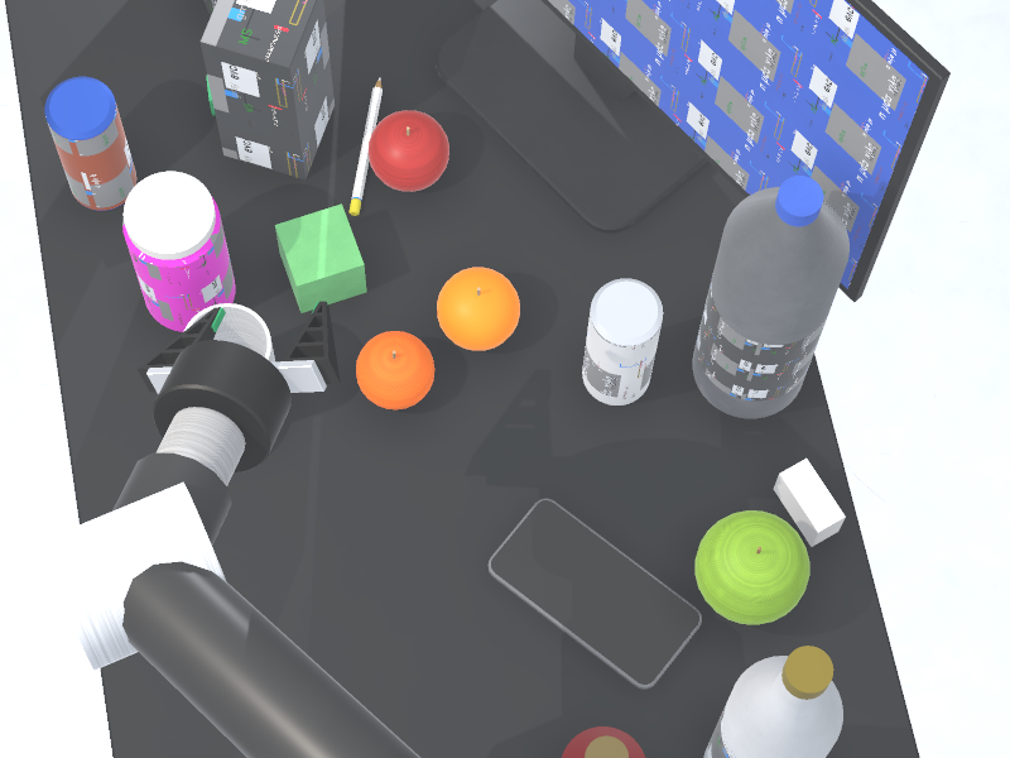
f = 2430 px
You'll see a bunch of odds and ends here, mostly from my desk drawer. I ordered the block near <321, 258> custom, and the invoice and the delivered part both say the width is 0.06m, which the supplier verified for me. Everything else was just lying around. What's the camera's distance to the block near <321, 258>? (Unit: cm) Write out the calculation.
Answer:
True size: about 6.0 cm (your figure)
Edge pixels: (286, 270), (356, 246)
Size in pixels = sqrt((356 - 286)^2 + (270 - 246)^2) = 74 px
Depth = focal length * true size / size in pixels = 2430 * 6.0 / 74 = 197.0 cm
